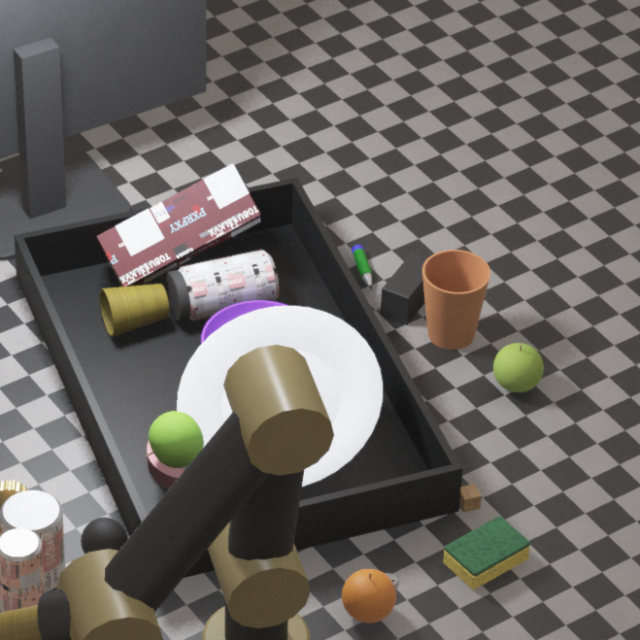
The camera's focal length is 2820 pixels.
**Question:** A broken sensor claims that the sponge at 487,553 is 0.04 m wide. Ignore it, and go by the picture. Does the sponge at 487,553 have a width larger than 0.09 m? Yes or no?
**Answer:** no

